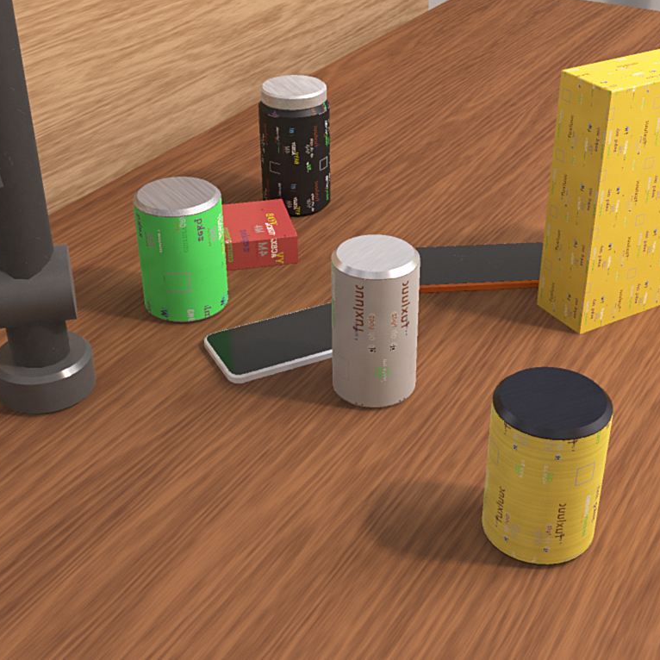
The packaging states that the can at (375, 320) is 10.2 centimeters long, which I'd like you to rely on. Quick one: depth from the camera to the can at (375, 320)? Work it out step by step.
Real size ≈ 10.2 cm (your figure)
Opposite edges: (375, 234), (375, 407)
Apparent size = 407 - 234 = 173 px
Focal length ≈ 1070 px
Distance = focal length × real size / apparent size = 1070 × 10.2 / 173 = 63.1 cm
